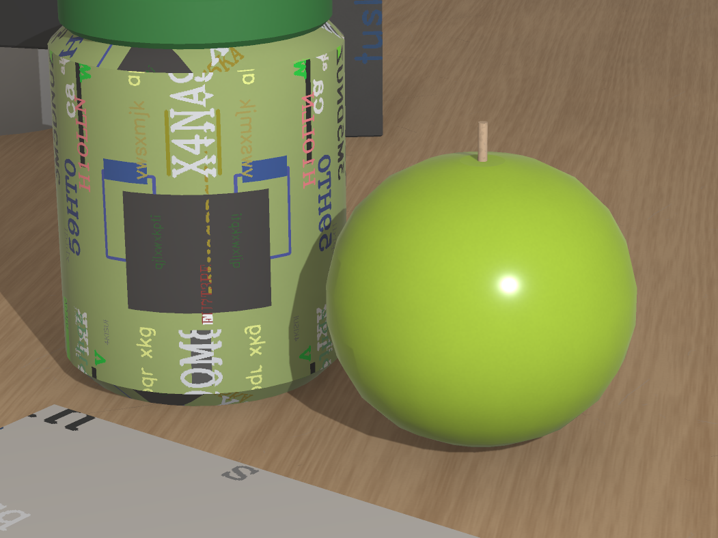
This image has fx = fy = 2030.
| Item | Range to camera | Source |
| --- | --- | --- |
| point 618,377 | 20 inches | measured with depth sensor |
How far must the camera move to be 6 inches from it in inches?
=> That comes to 14 inches.
